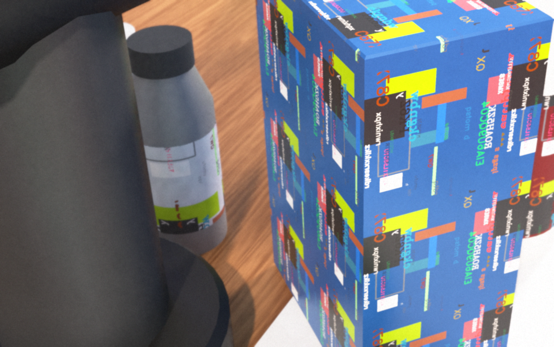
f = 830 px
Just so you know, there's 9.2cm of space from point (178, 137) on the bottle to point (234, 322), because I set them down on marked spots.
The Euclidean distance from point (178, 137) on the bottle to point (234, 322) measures 9.2cm.
